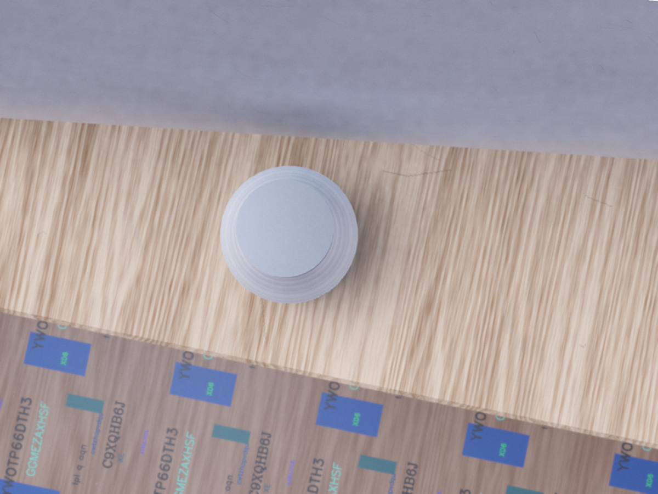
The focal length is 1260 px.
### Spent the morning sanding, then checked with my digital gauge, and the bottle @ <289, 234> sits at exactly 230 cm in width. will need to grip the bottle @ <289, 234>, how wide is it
That 230 cm doesn't fit this picture. I'd estimate 4.6 cm.

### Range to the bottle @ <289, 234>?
38.6 cm

